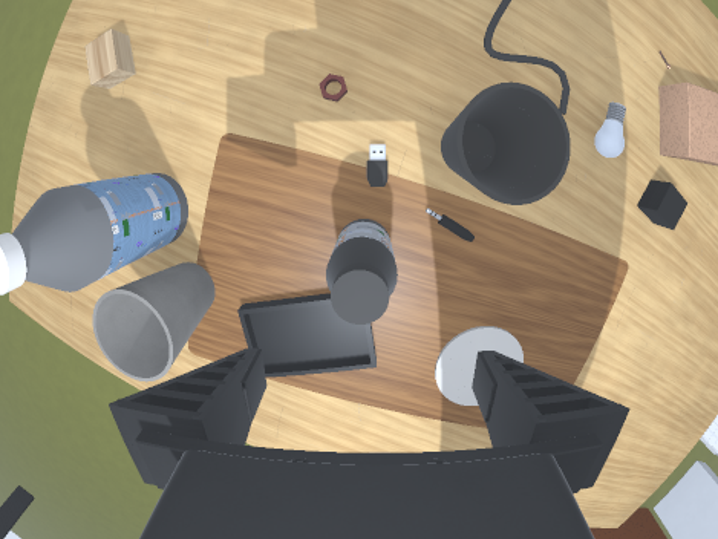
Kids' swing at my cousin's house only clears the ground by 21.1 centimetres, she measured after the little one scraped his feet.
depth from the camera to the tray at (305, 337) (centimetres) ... 32.8
